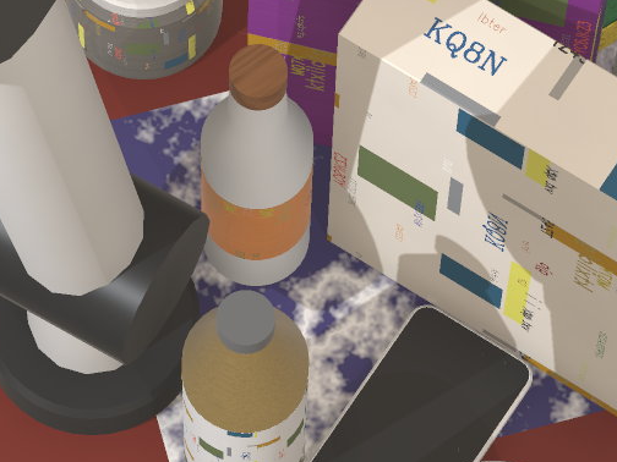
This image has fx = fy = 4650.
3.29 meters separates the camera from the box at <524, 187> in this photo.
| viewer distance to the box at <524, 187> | 3.29 meters |
